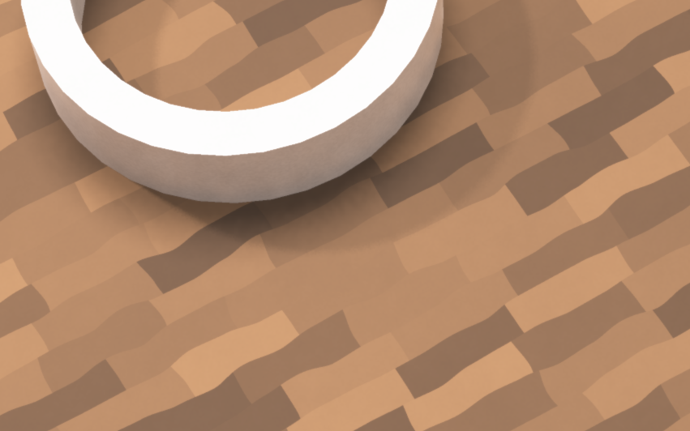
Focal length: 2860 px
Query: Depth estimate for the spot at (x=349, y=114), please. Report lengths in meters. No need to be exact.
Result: 0.65
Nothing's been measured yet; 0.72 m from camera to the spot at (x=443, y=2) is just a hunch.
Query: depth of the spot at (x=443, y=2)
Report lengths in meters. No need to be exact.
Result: 0.68
